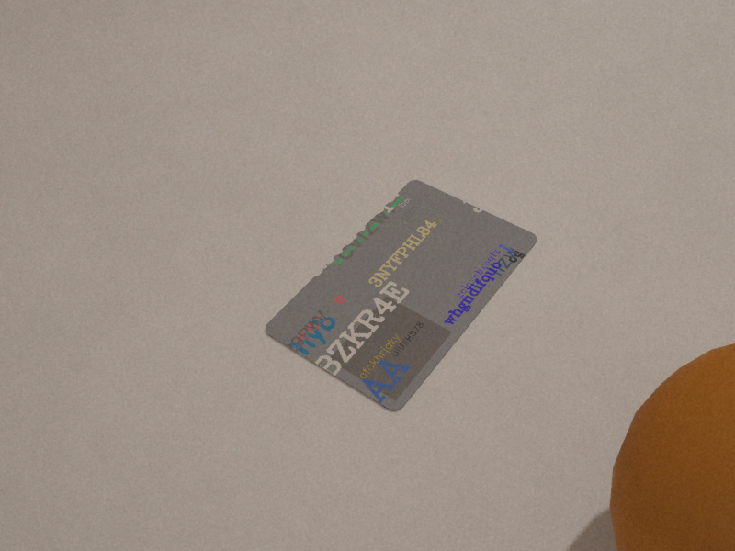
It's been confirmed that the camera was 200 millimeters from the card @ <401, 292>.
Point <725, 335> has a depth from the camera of 187 millimeters.
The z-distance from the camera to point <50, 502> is 169 millimeters.
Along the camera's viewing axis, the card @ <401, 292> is 200 millimeters out.
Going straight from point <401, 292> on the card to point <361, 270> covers 13 millimeters.
